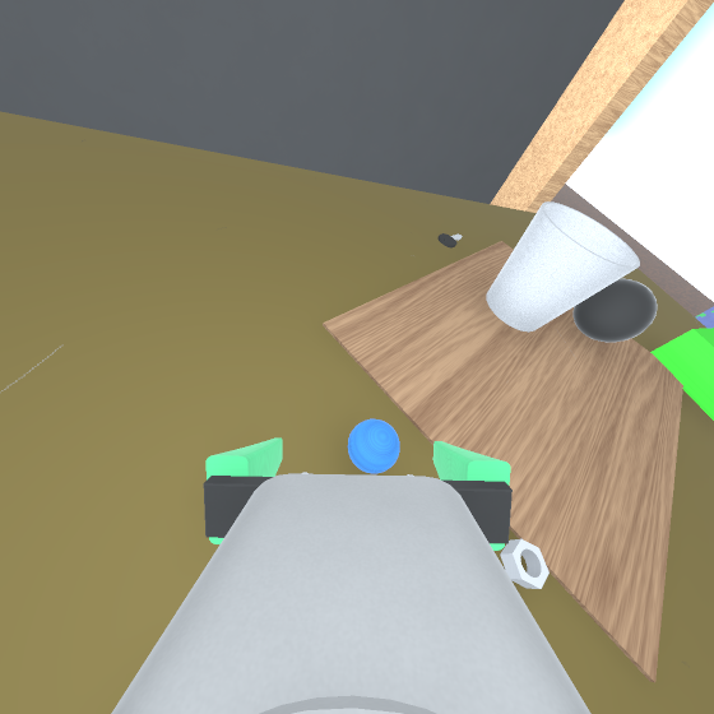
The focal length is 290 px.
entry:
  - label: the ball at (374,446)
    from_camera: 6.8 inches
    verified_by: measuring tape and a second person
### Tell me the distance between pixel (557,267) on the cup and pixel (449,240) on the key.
Approximately 7.2 inches.

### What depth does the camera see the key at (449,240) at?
Approximately 16.7 inches.

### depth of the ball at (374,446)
6.8 inches.

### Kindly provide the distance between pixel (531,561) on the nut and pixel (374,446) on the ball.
Approximately 5.2 inches.

